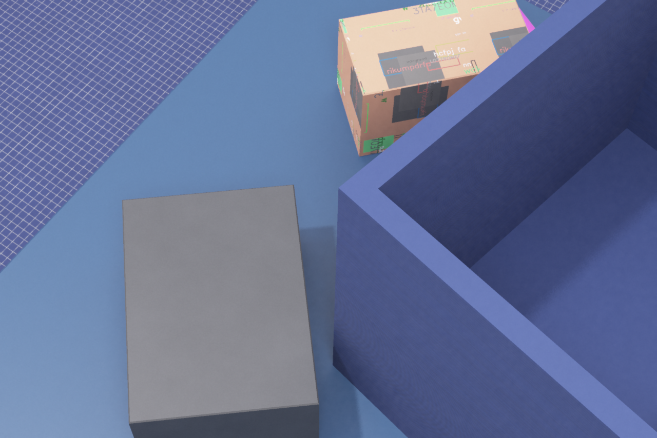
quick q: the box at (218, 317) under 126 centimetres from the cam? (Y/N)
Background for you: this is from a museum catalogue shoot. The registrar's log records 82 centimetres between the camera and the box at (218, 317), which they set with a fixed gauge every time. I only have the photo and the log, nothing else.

Y.

